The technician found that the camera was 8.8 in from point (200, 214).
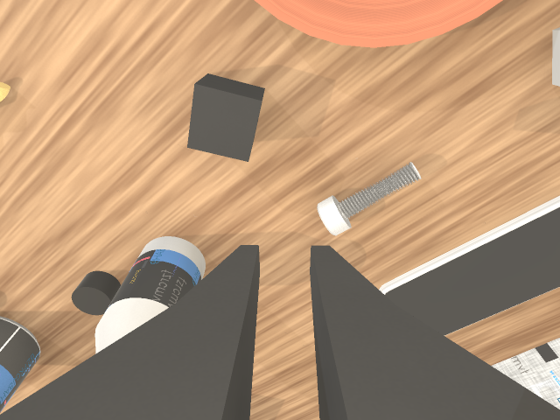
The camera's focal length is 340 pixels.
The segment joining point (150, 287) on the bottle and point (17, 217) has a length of 4.6 in.
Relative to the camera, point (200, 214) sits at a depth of 8.8 in.
